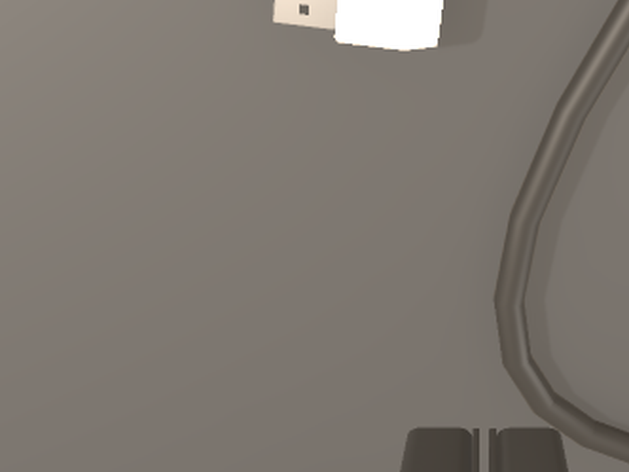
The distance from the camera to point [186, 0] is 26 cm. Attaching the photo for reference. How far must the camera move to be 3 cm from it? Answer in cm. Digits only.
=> 23
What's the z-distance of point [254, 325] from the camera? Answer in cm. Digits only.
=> 29.4
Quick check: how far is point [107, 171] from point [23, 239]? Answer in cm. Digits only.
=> 2.5
